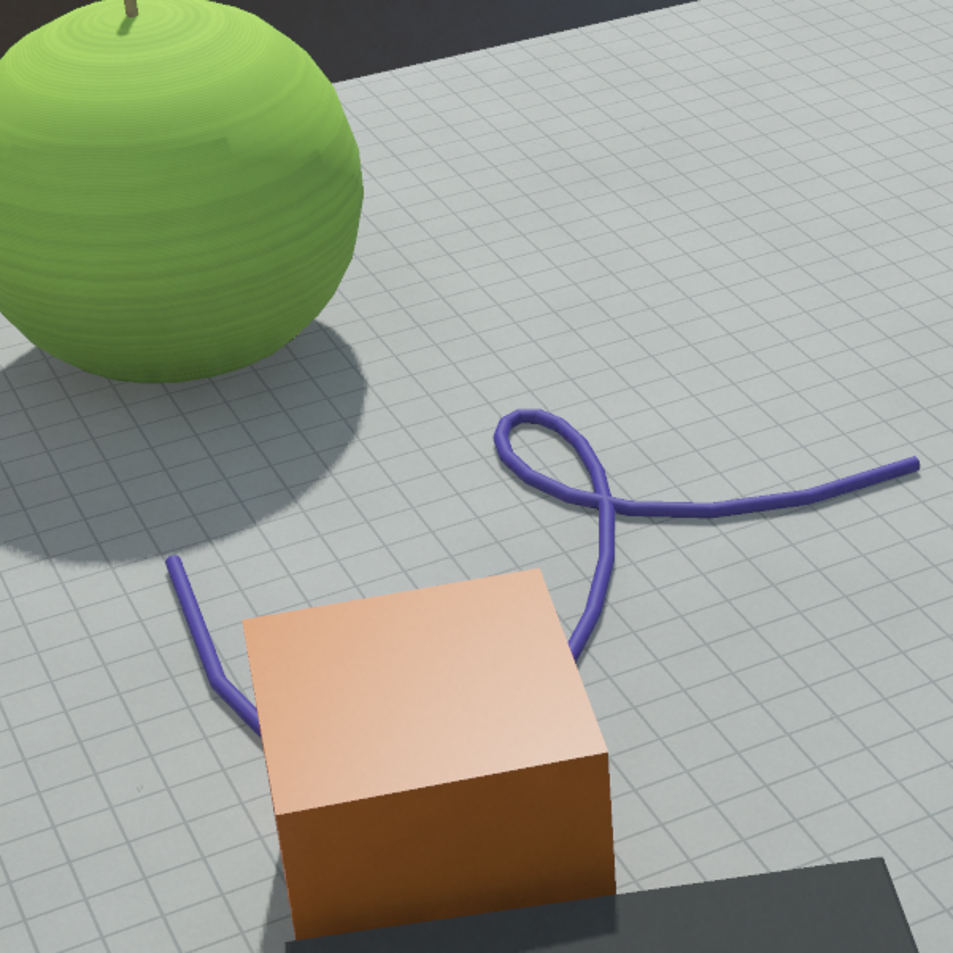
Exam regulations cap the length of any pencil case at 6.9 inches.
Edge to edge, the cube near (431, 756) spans 1.8 inches.
